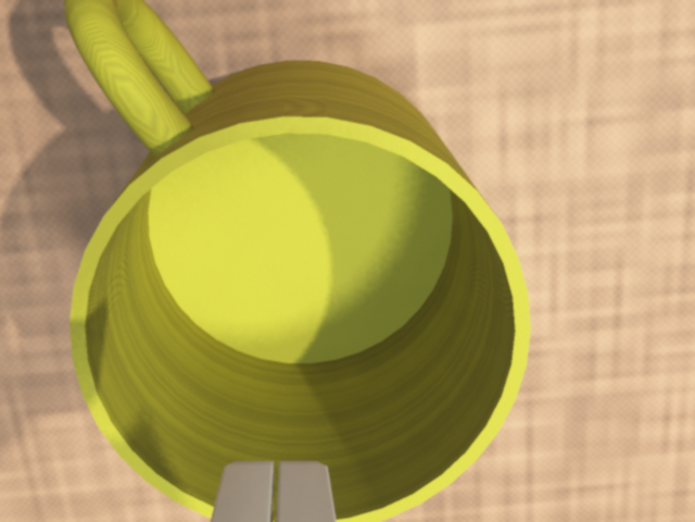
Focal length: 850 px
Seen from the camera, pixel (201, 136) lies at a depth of 15.3 centimetres.
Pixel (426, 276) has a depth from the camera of 24.5 centimetres.
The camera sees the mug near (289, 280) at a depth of 24.4 centimetres.
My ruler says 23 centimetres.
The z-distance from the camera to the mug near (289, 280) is 23 centimetres.
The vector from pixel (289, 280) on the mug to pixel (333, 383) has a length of 3 centimetres.
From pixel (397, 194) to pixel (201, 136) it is 8.7 centimetres.
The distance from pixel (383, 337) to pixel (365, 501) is 6.8 centimetres.
